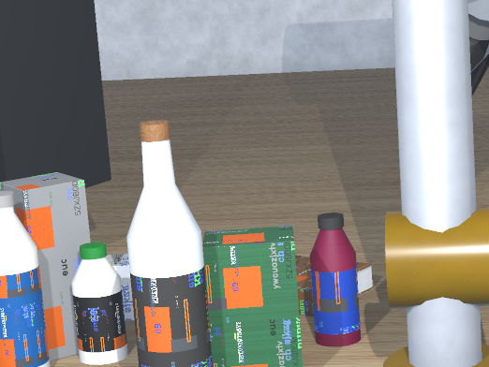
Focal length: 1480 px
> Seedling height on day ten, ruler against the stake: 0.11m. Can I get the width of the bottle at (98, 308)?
0.05m
